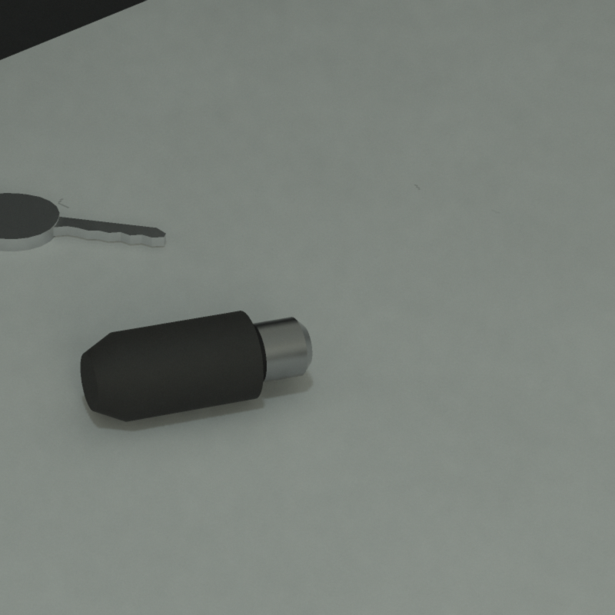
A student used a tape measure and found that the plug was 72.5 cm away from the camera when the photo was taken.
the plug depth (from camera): 72.5 cm.
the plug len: 6.8 cm.
